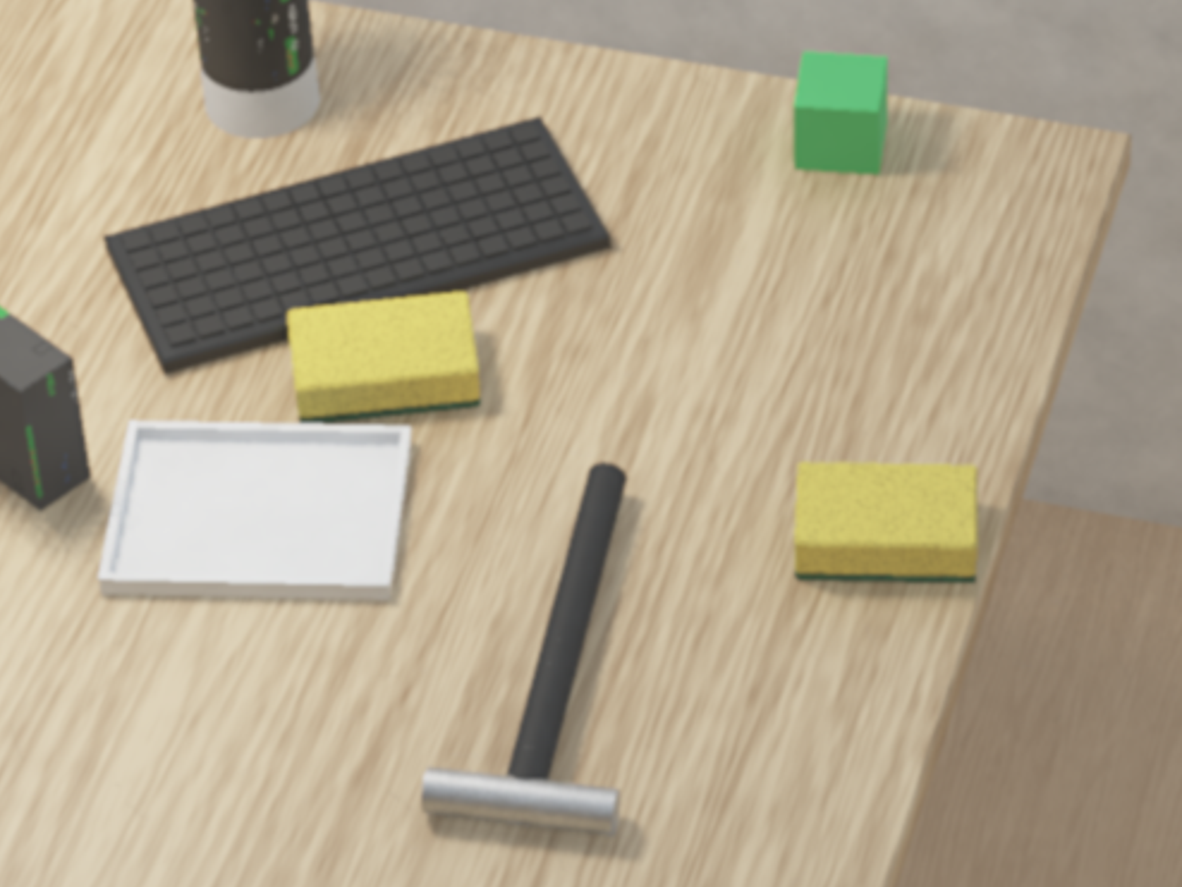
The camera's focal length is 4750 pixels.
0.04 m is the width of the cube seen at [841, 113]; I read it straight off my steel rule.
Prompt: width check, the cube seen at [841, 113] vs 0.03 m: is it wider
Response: yep

